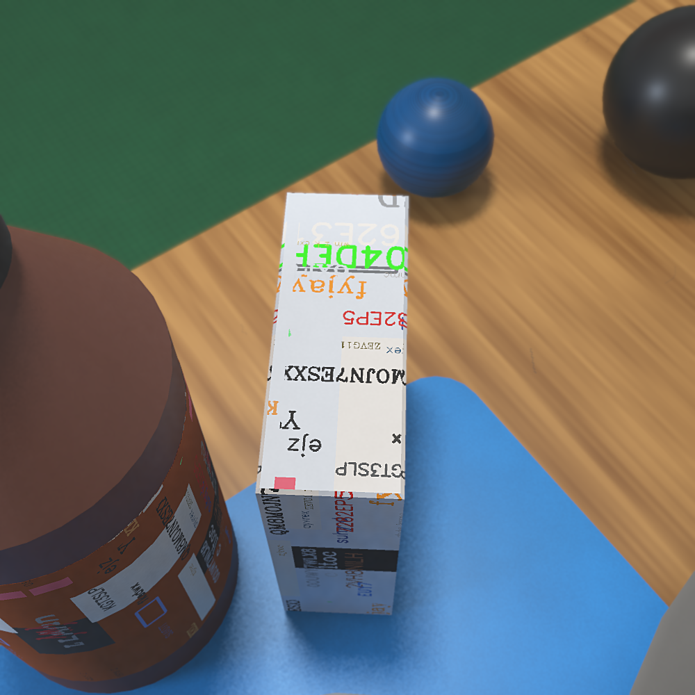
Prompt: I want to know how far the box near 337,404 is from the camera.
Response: The depth is 7.3 inches.

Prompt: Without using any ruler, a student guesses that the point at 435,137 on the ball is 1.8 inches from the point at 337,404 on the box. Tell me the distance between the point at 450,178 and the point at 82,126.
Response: I'd say 52.5 inches.

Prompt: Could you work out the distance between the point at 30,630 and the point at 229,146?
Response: That's roughly 53.5 inches.

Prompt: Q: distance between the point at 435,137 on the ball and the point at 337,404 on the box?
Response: approx 5.3 inches

